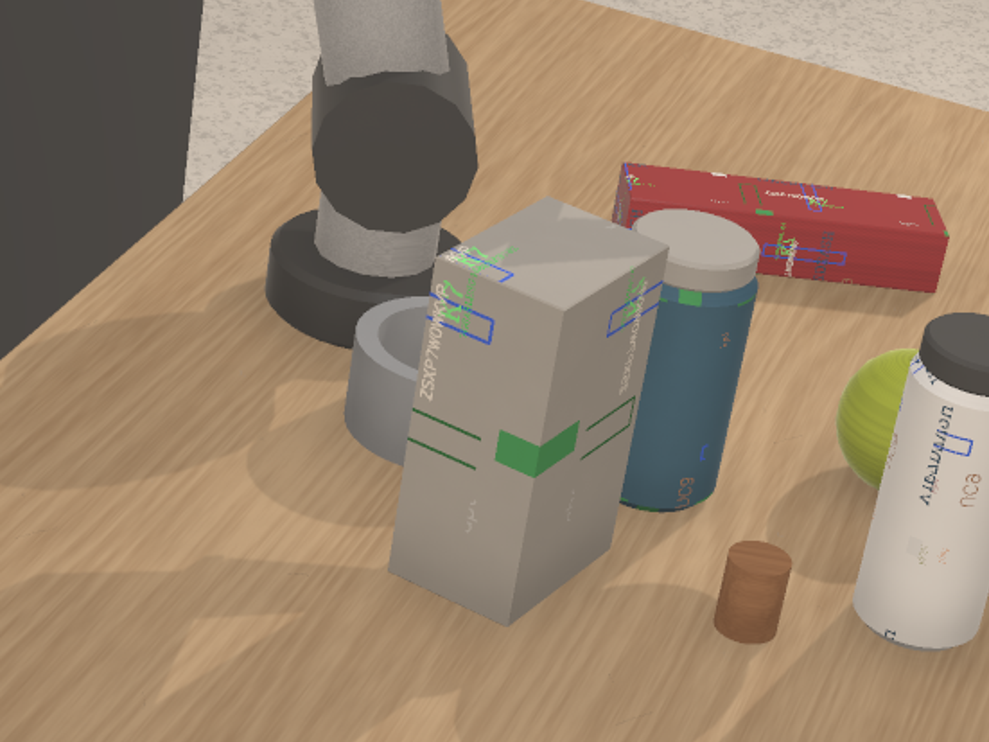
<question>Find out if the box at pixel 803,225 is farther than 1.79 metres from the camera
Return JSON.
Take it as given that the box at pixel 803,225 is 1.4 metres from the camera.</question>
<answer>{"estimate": false}</answer>
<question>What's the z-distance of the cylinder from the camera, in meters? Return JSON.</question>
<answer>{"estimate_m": 1.11}</answer>
